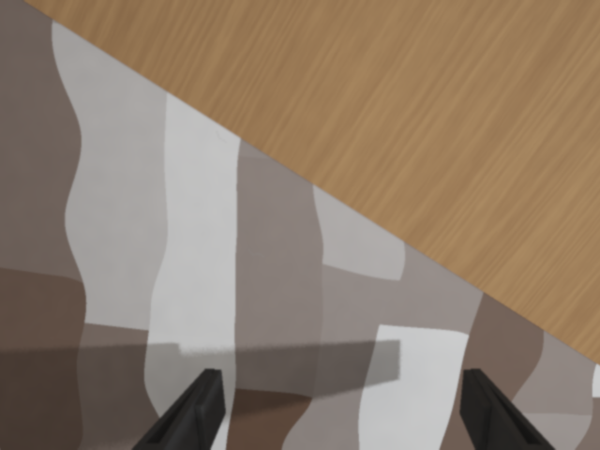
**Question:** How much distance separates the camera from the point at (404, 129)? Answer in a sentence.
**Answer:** Measured from the camera, the point at (404, 129) is 102 mm away.

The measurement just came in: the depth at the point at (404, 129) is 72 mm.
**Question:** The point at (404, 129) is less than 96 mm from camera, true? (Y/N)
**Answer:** Y

